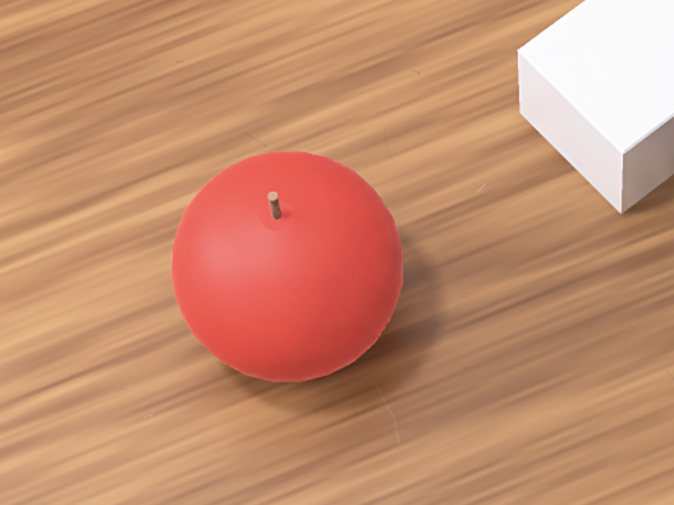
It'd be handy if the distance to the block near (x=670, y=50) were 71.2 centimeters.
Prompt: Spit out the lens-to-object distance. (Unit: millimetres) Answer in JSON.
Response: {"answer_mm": 696}

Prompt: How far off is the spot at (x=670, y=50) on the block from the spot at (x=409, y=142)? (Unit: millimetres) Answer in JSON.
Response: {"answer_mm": 79}

